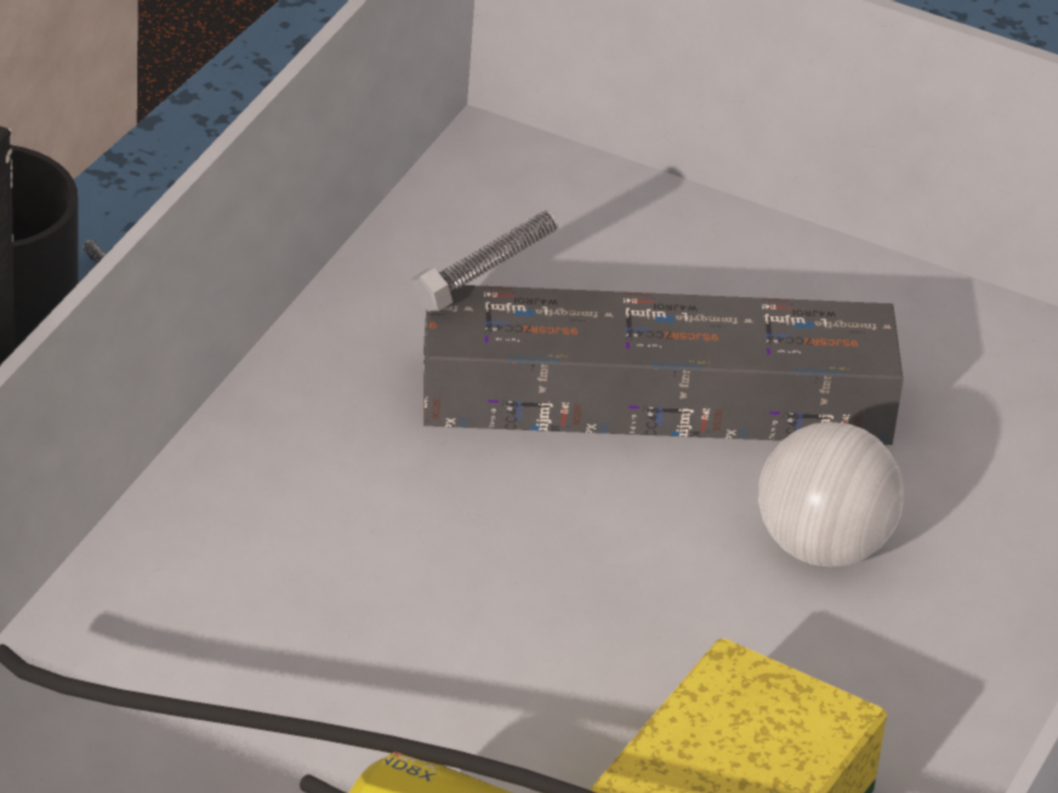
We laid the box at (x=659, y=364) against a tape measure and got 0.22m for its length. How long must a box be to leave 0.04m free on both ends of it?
0.3m
